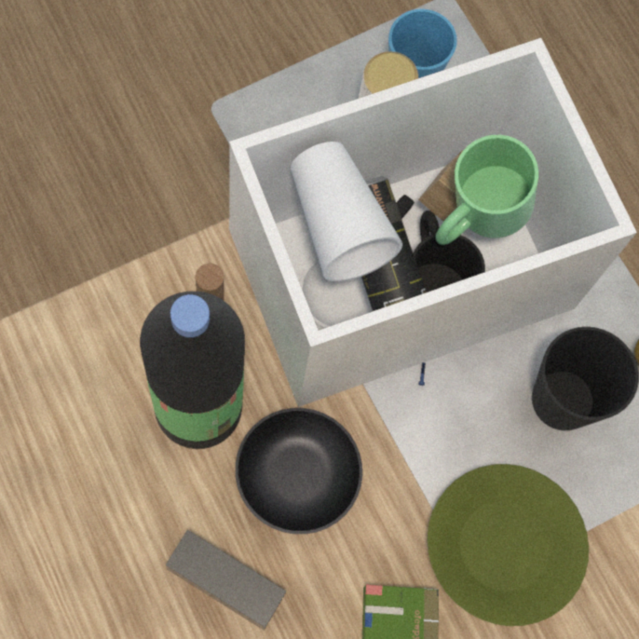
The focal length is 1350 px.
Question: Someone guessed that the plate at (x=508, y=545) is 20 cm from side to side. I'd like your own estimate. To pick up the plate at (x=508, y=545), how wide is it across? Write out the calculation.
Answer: Distance from the camera ≈ 127.8 cm
Edges: (428, 544), (588, 544)
Apparent size = 588 − 428 = 160 px
Real size = distance from the camera × apparent size / focal length = 127.8 × 160 / 1350 = 15.1 cm
